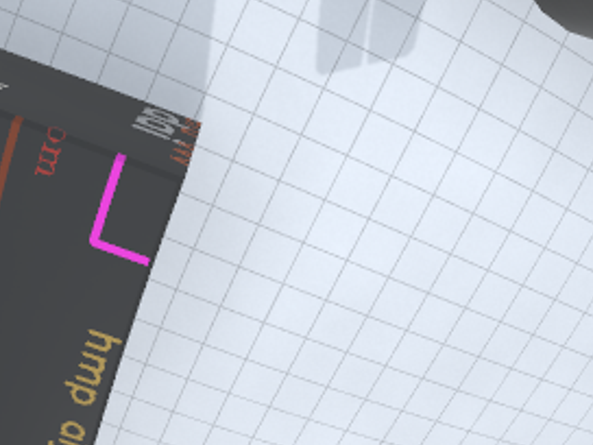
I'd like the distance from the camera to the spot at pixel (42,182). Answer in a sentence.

Relative to the camera, the spot at pixel (42,182) sits at a depth of 87 mm.

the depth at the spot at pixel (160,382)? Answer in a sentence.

The spot at pixel (160,382) is at a depth of 145 mm.

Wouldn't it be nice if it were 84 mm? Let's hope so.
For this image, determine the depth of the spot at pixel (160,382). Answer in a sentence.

The distance between the lens and the spot at pixel (160,382) is 145 mm.

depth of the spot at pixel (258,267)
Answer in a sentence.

The range from the camera to the spot at pixel (258,267) is 137 mm.

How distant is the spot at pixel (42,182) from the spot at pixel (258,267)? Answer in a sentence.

The spot at pixel (258,267) and the spot at pixel (42,182) are 59 mm apart.

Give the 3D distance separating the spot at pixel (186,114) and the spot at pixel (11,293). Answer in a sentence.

Taking depth into account, the spot at pixel (186,114) and the spot at pixel (11,293) are 50 mm apart.

